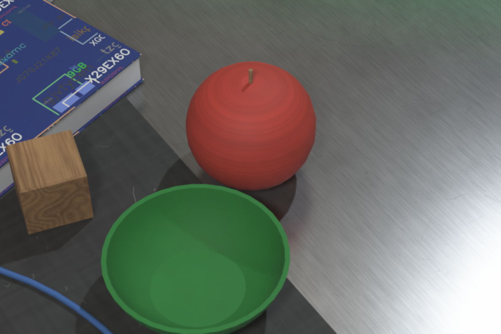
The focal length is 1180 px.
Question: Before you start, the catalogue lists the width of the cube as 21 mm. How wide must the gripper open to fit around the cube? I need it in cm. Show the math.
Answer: True size ≈ 2.1 cm (given)
So the width is 2.1 cm.
